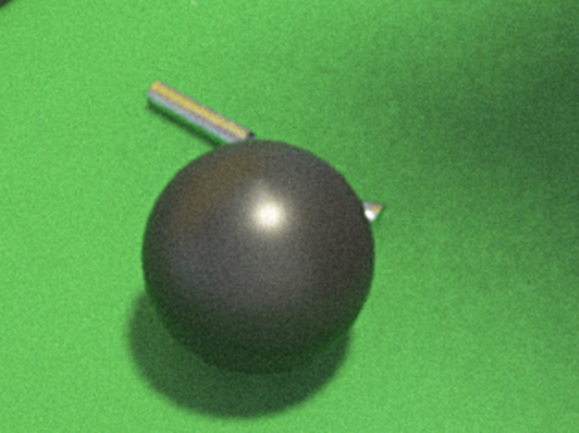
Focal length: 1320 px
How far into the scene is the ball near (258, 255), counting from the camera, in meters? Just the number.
0.293
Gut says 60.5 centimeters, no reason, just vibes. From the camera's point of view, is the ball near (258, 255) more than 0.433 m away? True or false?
False.
